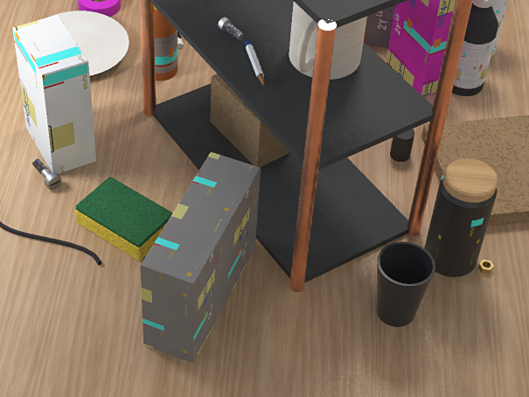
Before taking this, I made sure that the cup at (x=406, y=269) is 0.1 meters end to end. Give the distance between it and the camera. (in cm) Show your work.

True span = 10.0 cm (from the question)
Endpoints: (404, 325), (406, 242)
Span in pixels = sqrt((406 - 404)^2 + (325 - 242)^2) = 83 px
Focal length ≈ 1160 px
Distance = focal length * true span / span in pixels = 1160 * 10.0 / 83 = 139.8 cm
